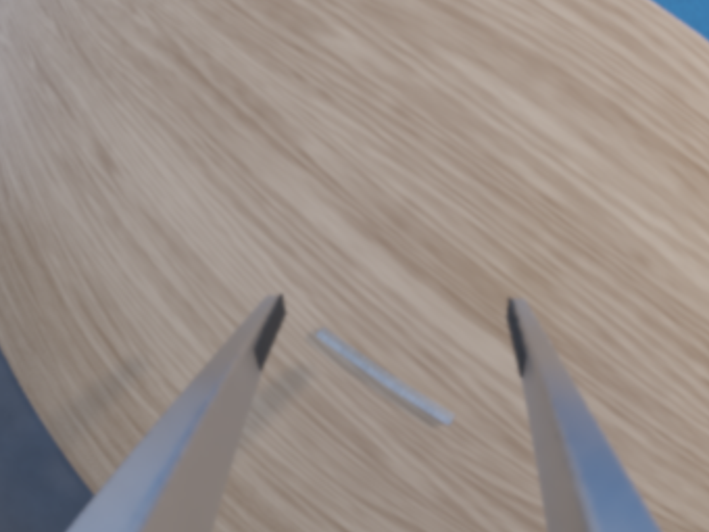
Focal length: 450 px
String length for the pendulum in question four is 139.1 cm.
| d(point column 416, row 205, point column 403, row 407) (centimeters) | 9.3 |
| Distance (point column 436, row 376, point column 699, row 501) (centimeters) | 14.8 |
